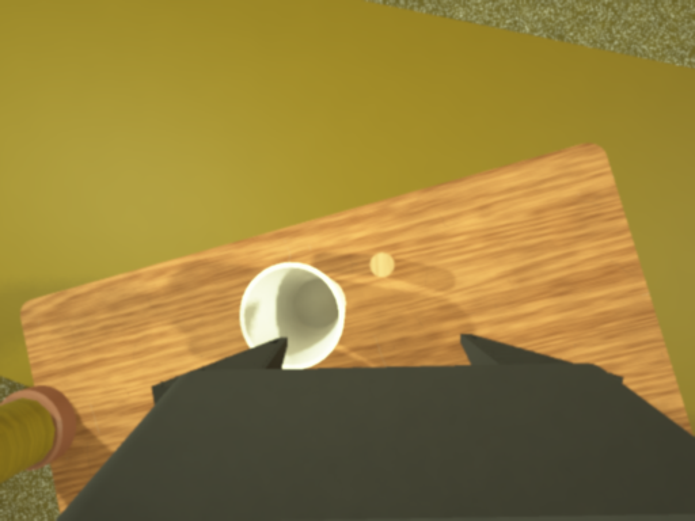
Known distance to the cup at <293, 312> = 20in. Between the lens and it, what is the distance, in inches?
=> 20
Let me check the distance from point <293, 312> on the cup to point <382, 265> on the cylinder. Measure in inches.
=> 6.3
